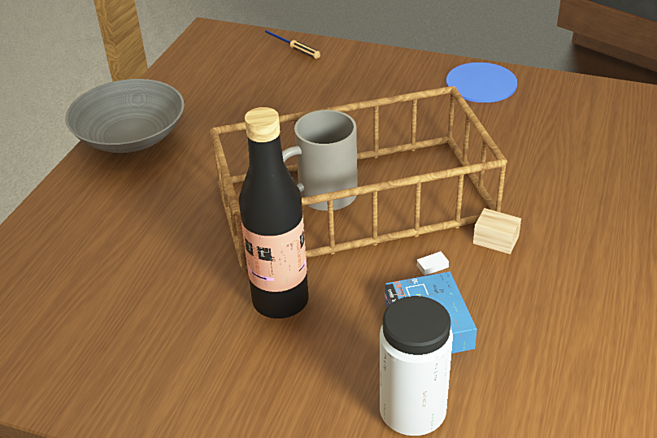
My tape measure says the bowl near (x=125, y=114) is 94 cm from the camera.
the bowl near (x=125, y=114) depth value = 94 cm.
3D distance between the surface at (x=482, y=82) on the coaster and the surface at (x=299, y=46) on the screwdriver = 22 cm.
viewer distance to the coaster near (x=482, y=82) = 96.7 cm.
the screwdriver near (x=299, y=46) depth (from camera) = 102.9 cm.
